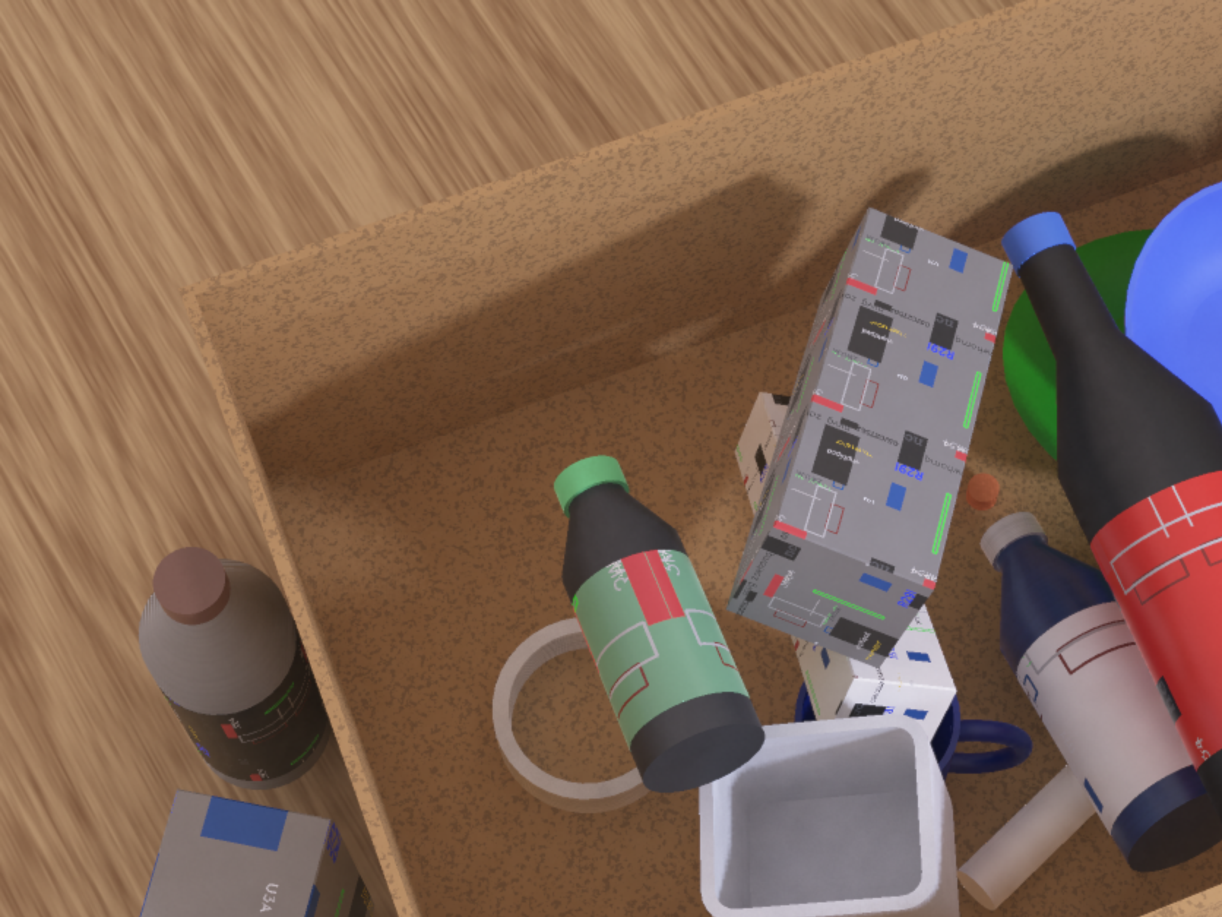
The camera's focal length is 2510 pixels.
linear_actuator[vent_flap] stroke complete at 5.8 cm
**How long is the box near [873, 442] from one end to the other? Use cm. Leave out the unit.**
19

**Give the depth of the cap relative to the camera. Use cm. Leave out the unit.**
125

